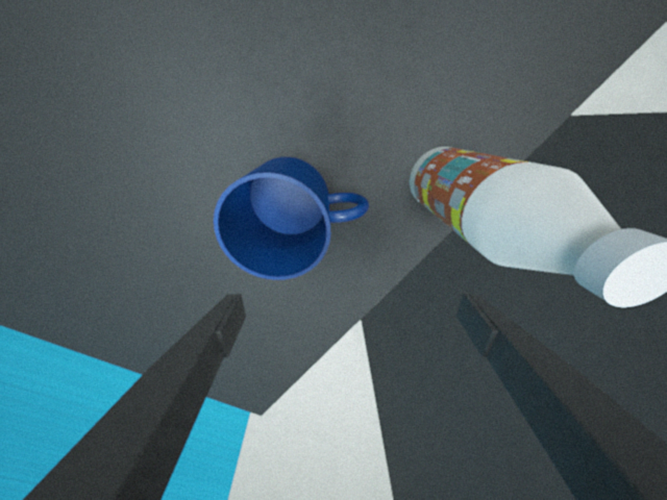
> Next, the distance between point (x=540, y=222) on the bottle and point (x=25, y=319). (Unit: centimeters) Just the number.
59.4
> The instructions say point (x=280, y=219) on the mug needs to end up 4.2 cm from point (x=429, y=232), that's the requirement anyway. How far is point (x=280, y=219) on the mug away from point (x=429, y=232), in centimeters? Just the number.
18.2
